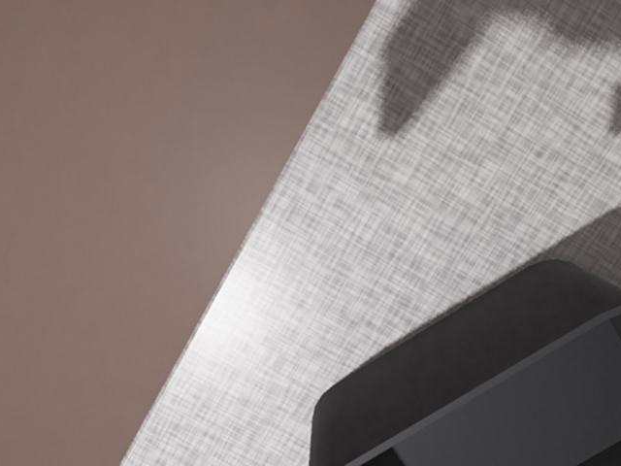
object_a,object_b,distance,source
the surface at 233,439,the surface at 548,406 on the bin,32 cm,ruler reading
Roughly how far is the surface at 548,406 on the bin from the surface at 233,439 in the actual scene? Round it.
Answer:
Straight line: 32 cm.
